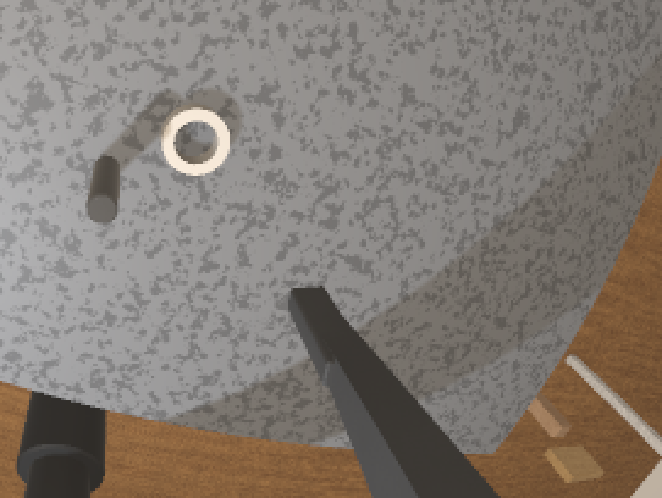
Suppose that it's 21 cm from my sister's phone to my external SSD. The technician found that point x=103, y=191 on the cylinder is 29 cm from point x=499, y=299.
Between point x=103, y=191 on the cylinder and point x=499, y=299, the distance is 29 cm.
